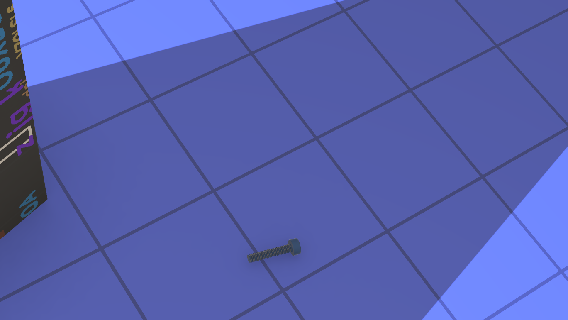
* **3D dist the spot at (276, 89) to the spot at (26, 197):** 10.5 cm
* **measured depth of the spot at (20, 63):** 28.3 cm
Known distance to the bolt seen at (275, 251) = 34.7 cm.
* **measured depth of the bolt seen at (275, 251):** 34.7 cm
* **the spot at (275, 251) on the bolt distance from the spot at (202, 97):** 7.1 cm
